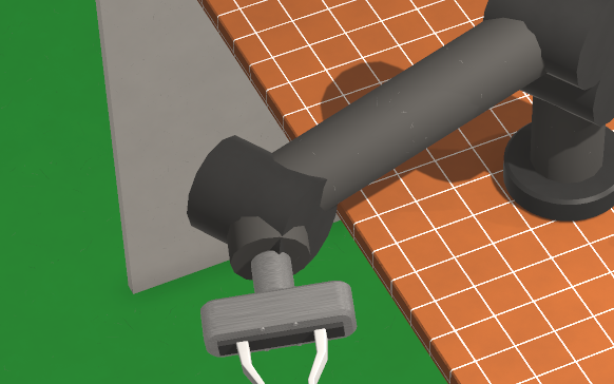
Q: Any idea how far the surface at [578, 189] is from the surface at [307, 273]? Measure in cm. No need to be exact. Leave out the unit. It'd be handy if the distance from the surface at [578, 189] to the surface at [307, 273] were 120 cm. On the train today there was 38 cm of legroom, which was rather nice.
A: 129
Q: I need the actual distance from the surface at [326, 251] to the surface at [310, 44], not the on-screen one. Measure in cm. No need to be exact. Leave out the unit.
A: 108
